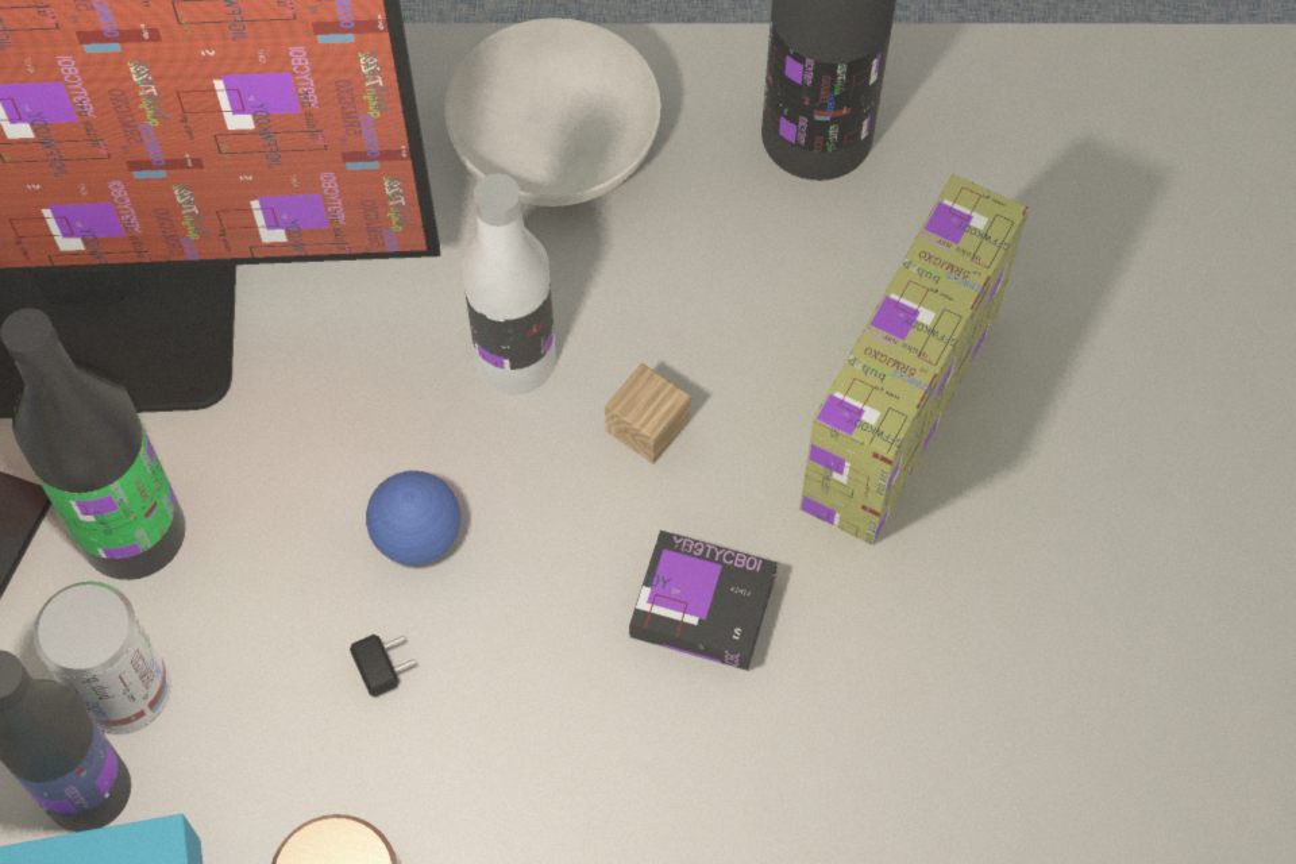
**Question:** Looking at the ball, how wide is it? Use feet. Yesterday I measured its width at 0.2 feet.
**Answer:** 0.2

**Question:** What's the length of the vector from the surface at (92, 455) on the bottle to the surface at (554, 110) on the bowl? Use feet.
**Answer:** 1.6

